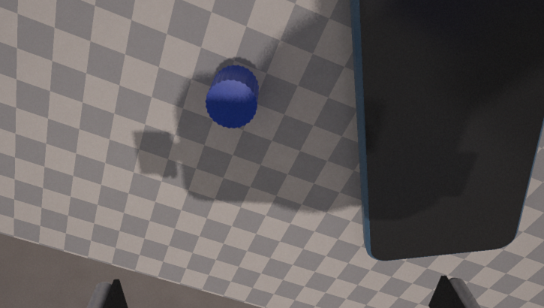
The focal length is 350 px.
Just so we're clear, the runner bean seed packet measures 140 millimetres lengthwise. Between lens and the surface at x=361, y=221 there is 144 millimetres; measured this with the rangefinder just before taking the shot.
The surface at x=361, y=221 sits 144 millimetres from the camera.
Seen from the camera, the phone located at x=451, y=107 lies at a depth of 112 millimetres.
